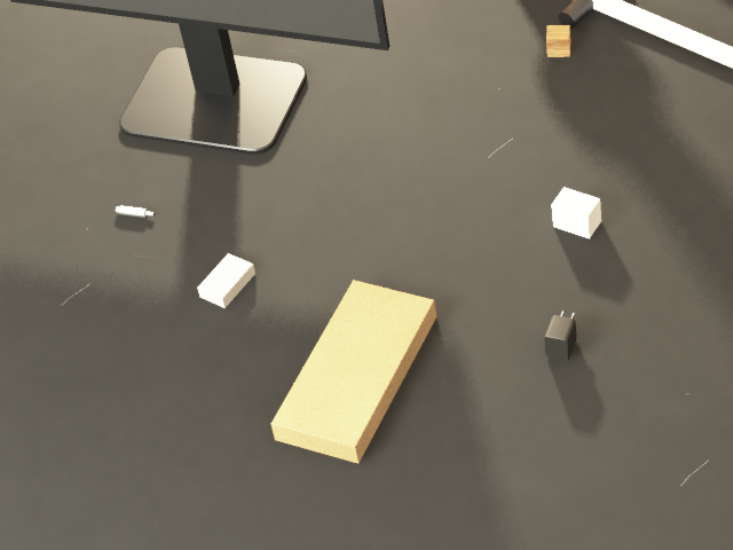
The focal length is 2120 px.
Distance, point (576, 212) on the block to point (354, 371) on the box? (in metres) 0.34 m.
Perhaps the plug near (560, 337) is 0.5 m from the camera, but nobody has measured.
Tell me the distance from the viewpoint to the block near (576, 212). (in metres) 2.55 m.
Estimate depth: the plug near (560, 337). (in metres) 2.42 m.
